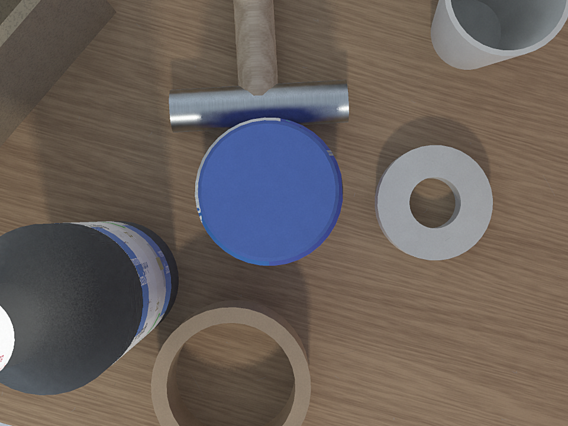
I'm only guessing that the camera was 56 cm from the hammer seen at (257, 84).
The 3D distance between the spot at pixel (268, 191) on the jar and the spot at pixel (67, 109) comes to 17.3 cm.
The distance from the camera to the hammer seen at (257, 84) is 57.5 cm.
